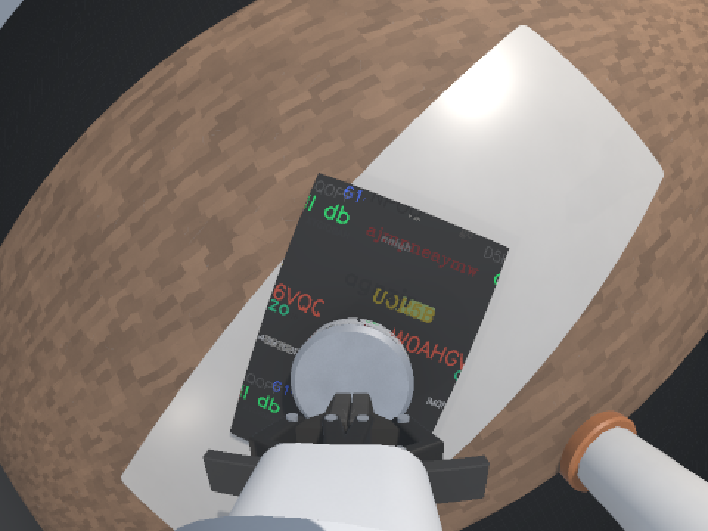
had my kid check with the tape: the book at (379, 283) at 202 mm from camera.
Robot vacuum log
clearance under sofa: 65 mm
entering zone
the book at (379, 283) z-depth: 202 mm.
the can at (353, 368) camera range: 174 mm.
